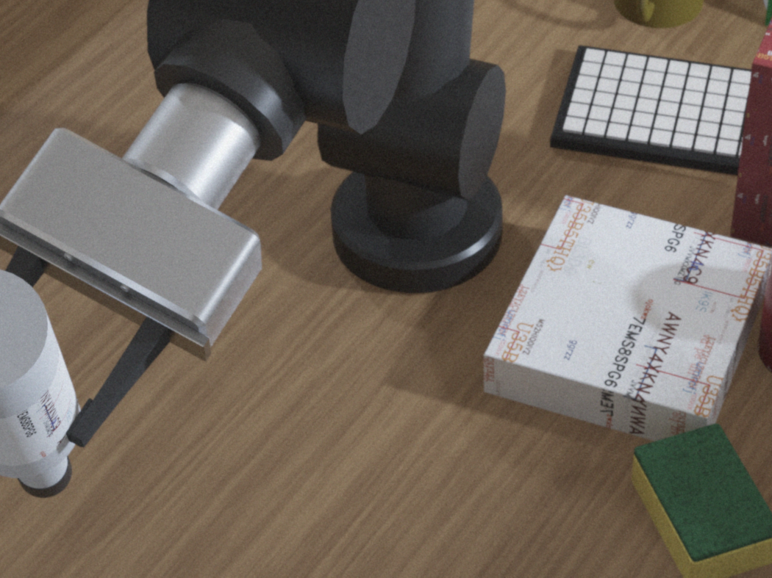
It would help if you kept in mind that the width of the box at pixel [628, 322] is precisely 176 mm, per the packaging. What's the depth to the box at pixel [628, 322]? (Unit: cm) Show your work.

Physical span ≈ 17.6 cm (as stated)
Edges: (517, 288), (741, 353)
Apparent span = √((741 − 517)² + (353 − 288)²) = 233 px
Focal length ≈ 1910 px
Distance = focal length × physical span / apparent span = 1910 × 17.6 / 233 = 144.3 cm
